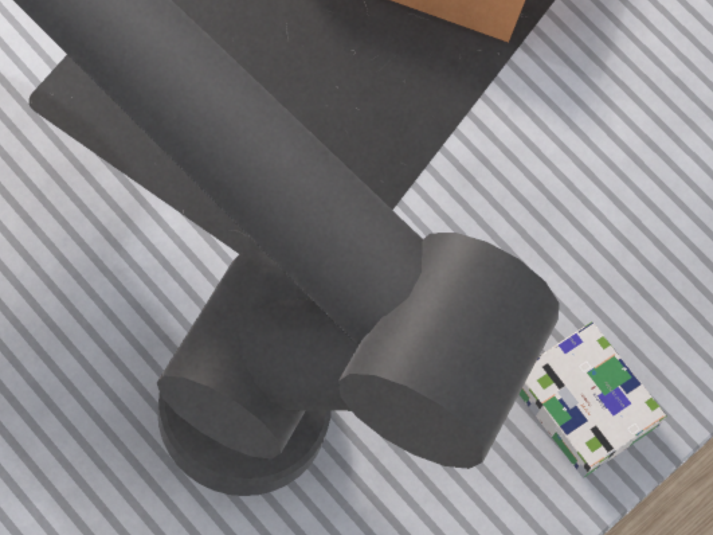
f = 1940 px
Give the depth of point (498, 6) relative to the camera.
roughly 1.584 m
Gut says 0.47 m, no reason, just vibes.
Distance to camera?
roughly 1.584 m
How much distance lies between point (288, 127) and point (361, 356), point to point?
roughly 0.165 m
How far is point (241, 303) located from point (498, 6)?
roughly 0.405 m
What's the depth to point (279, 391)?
roughly 1.281 m
